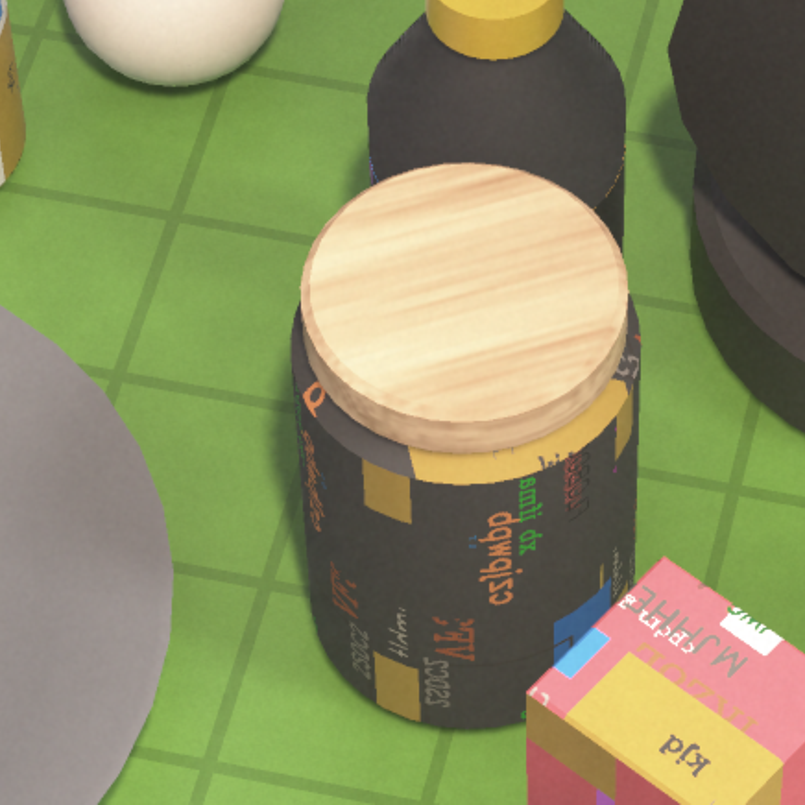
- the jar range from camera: 88cm
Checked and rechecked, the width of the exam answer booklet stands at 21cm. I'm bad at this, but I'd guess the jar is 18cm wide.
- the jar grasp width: 7cm
